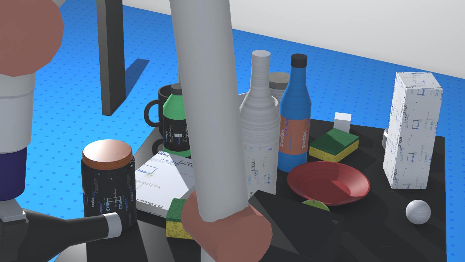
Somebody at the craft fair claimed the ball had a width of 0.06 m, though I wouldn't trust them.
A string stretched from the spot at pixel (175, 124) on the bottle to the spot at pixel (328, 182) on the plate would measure 0.32 m.
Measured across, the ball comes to 0.04 m.
